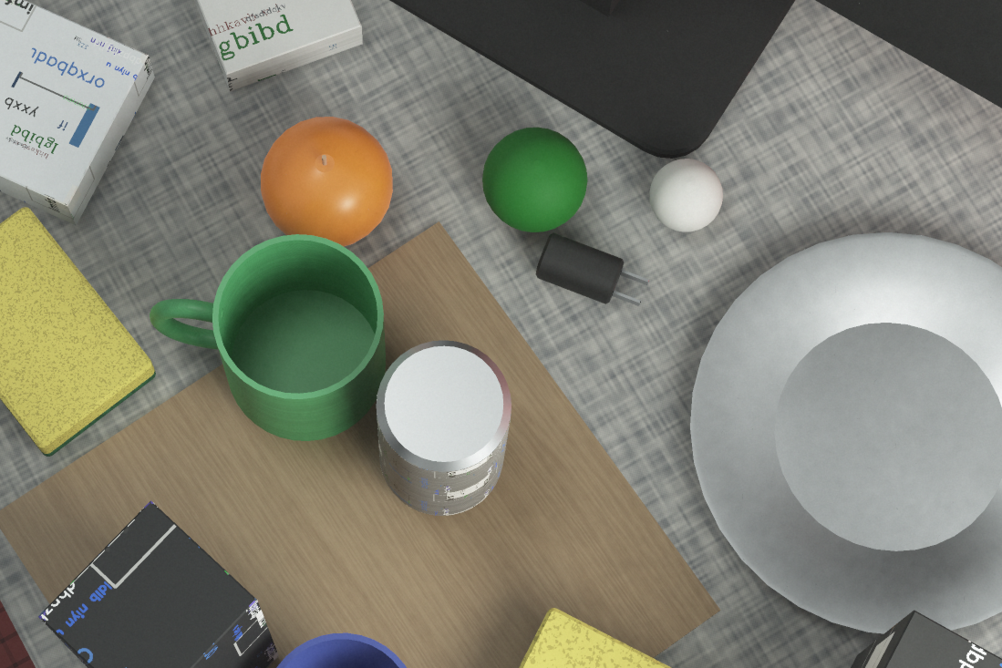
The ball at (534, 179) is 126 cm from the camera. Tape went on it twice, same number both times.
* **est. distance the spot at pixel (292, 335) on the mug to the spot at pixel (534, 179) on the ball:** 15 cm
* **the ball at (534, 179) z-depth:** 126 cm
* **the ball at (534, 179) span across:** 5 cm
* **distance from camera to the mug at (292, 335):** 128 cm
